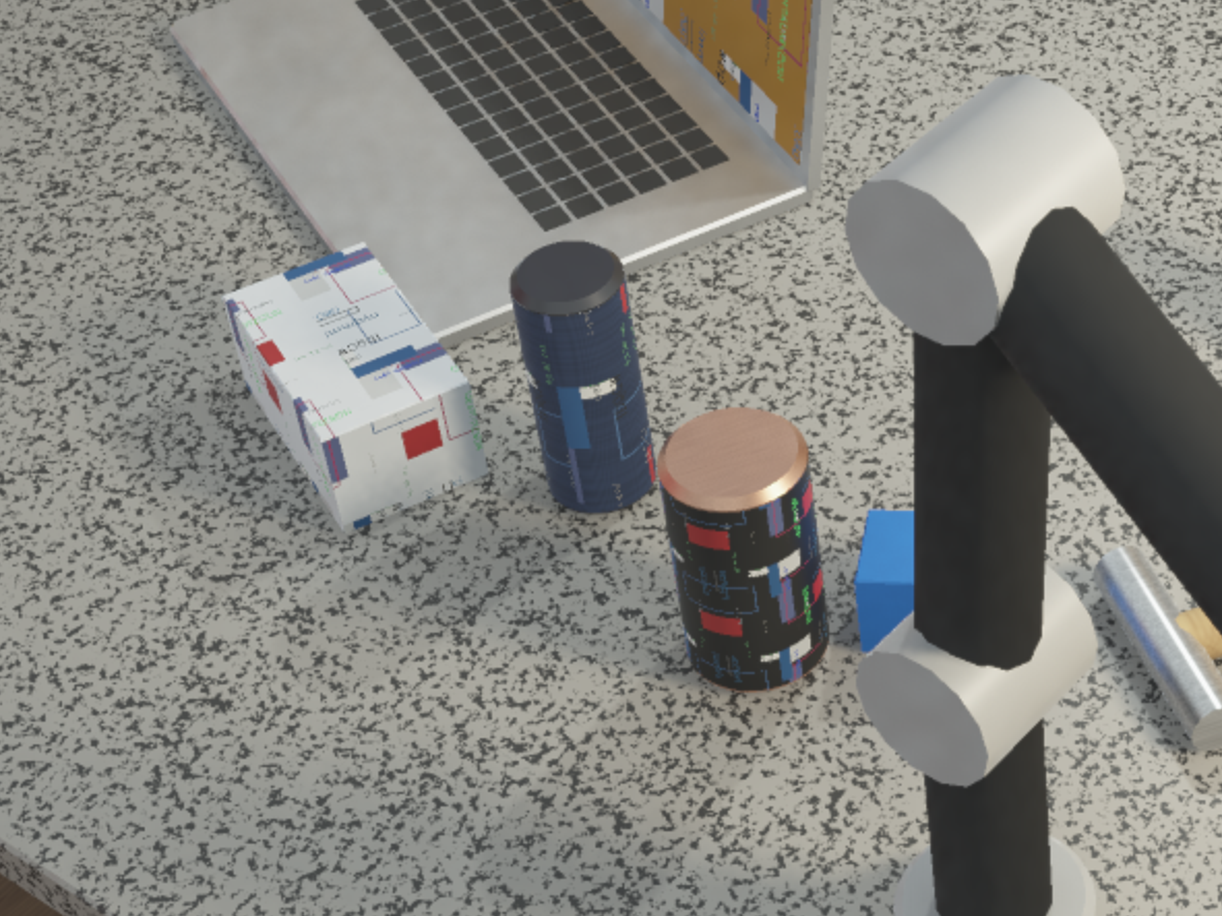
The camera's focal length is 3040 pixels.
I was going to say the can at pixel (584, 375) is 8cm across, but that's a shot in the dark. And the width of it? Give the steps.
Depth: about 141.9 cm
Edge pixels: (530, 388), (640, 366)
Apparent size = sqrt((640 - 530)^2 + (388 - 366)^2) = 112 px
Actual size = depth * apparent size / focal length = 141.9 * 112 / 3040 = 5.2 cm
